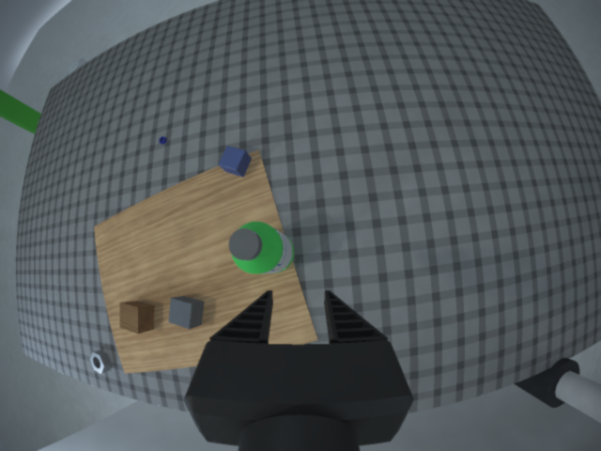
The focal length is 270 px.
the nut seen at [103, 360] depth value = 37 cm
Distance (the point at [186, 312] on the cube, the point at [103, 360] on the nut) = 25 cm
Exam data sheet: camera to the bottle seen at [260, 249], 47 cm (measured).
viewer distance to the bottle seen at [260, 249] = 47 cm
